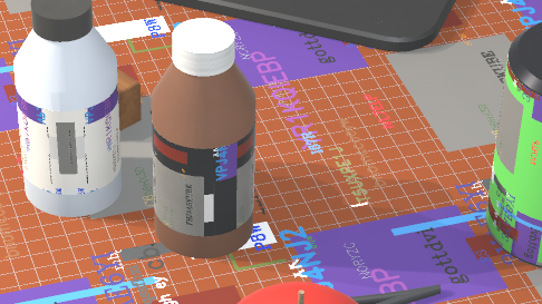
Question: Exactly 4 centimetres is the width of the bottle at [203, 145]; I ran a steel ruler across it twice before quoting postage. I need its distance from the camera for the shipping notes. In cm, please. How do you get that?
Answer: Actual size = 4.0 cm (given)
Endpoints: (152, 138), (254, 138)
Size in pixels = 254 − 152 = 102 px
Focal length ≈ 1800 px
Distance = focal length × actual size / size in pixels = 1800 × 4.0 / 102 = 70.6 cm
